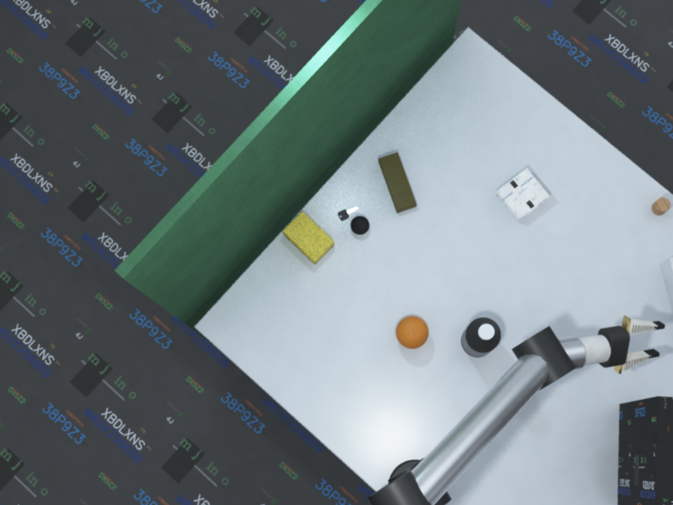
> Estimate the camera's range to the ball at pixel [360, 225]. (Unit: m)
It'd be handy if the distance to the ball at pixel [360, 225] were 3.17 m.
Close to 2.29 m.
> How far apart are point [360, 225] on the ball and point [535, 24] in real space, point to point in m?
roughly 1.31 m
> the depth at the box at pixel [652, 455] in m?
Around 1.96 m.
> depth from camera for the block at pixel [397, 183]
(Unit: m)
It's about 2.32 m away.
